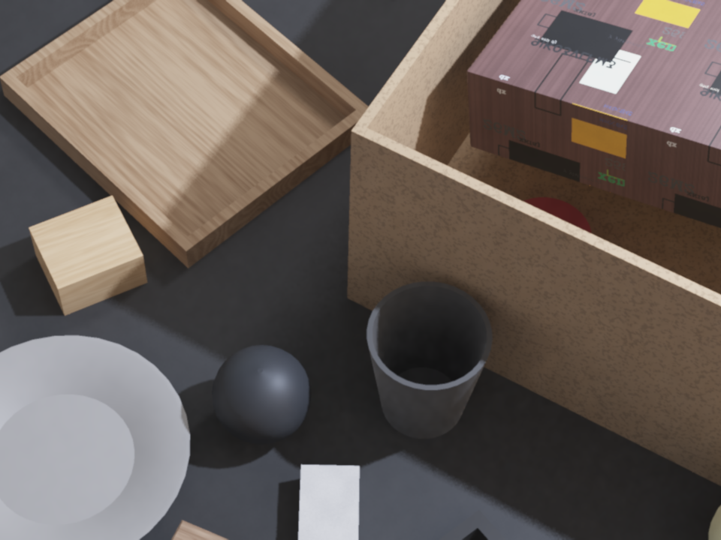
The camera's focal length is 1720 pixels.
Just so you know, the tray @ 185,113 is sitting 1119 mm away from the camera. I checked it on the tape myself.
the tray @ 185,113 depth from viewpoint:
1119 mm.
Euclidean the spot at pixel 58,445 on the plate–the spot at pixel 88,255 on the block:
117 mm.
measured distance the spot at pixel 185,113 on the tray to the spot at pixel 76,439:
243 mm.
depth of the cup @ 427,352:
1009 mm.
